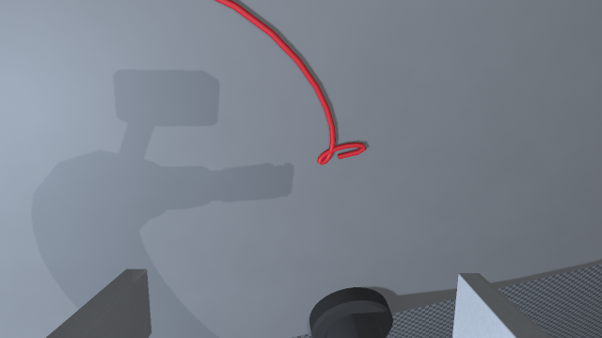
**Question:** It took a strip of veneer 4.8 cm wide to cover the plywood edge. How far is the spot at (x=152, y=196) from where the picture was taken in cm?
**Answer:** 29.6 cm.

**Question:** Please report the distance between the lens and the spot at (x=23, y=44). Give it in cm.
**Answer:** 22.8 cm.

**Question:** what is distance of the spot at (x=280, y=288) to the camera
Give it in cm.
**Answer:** 37 cm.

